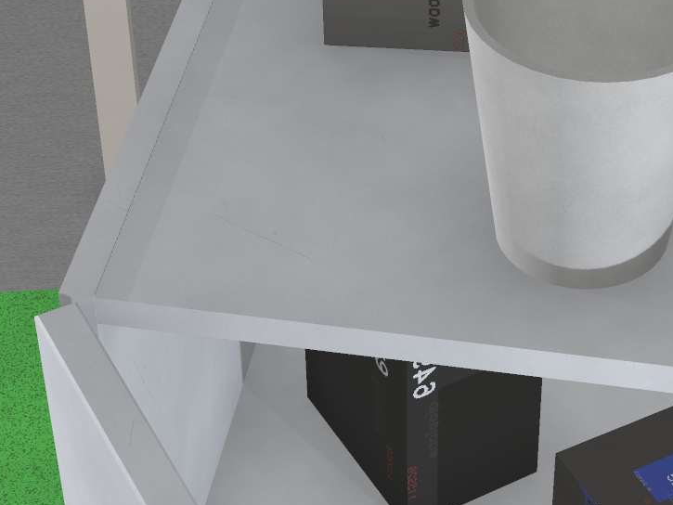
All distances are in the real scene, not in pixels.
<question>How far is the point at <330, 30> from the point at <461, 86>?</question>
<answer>Approx. 5.2 cm</answer>
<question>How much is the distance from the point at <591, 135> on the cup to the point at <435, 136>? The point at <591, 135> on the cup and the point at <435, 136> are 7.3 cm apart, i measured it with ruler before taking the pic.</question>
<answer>7.3 cm</answer>
